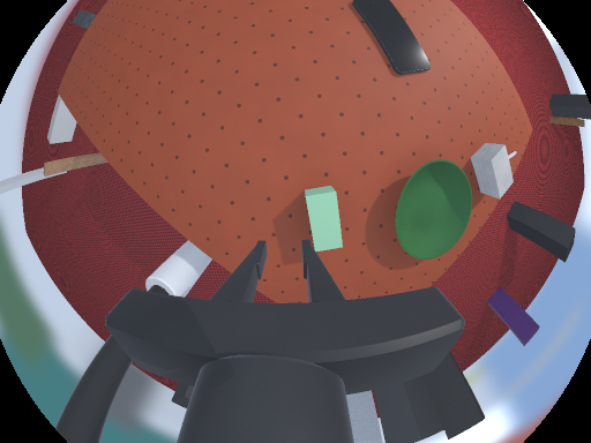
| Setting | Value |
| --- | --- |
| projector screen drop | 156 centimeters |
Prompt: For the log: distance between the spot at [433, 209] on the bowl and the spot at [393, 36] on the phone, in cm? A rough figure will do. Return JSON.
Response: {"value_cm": 29}

